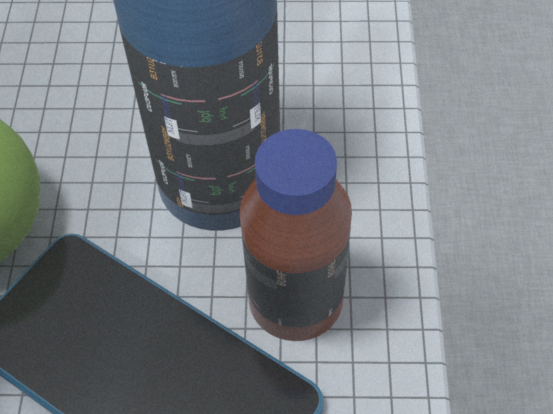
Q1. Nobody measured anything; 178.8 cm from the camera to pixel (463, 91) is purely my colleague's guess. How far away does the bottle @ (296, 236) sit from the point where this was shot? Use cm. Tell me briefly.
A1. Maybe 32.6 cm.

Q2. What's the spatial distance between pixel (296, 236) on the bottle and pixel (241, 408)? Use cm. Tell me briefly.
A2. roughly 9 cm

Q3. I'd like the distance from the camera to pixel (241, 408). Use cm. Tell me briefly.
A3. Looks like 37.1 cm.

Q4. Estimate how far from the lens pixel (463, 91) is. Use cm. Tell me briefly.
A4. Close to 168 cm.

